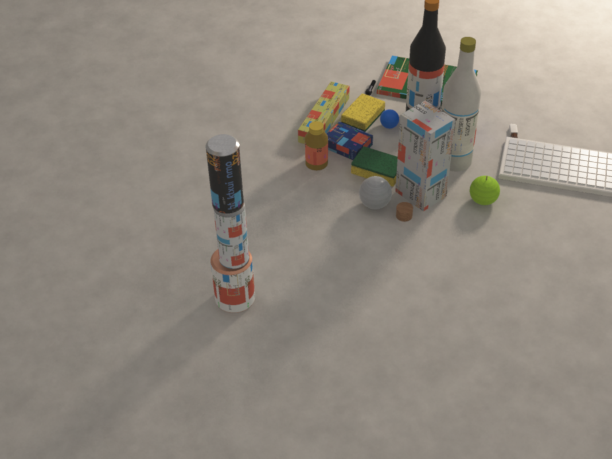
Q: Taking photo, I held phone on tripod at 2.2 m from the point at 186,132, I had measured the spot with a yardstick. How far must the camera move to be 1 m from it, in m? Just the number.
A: 1.2
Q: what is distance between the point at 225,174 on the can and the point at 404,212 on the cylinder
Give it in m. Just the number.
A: 0.5
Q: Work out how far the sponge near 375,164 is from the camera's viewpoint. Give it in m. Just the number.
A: 2.1
